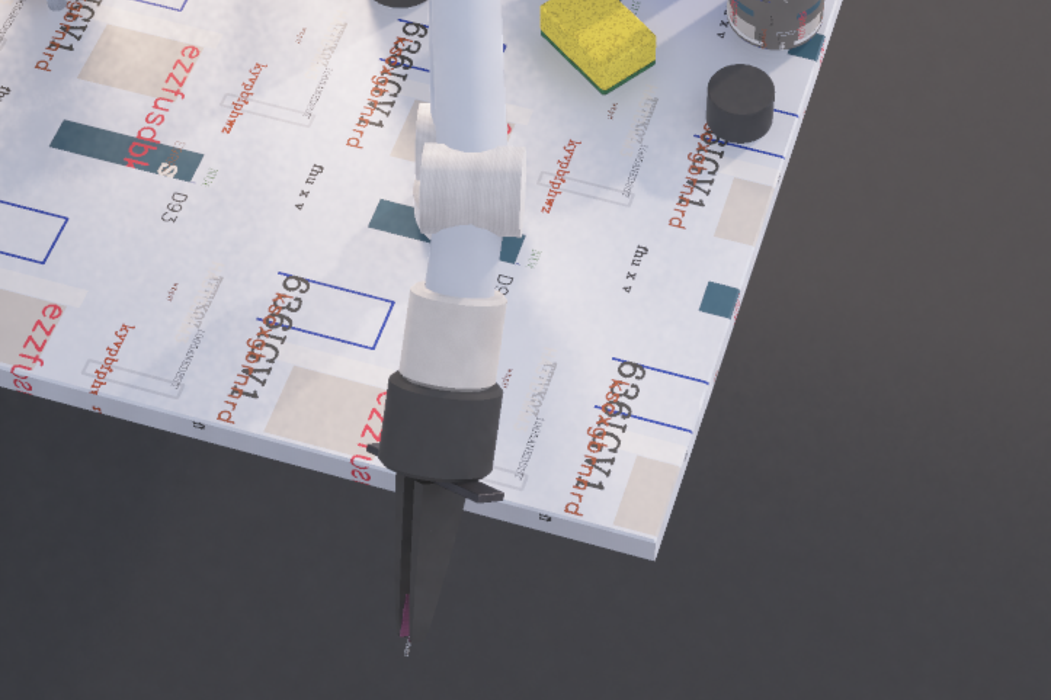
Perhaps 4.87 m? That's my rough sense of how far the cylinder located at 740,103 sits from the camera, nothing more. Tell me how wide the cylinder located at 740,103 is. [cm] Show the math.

Distance ≈ 232.9 cm
Endpoints: (707, 103), (774, 103)
Size in pixels = 774 − 707 = 67 px
Focal length ≈ 2810 px
Actual size = distance × size in pixels ÷ focal length = 232.9 × 67 ÷ 2810 = 5.6 cm
